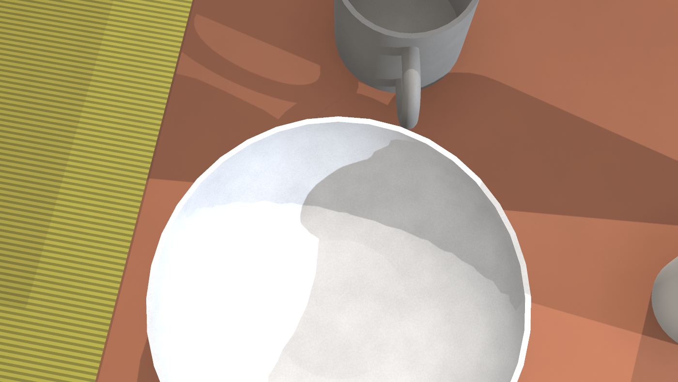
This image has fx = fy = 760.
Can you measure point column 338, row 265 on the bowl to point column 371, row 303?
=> 29 millimetres
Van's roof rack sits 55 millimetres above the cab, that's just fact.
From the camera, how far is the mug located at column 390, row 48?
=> 410 millimetres
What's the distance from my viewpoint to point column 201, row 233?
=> 417 millimetres
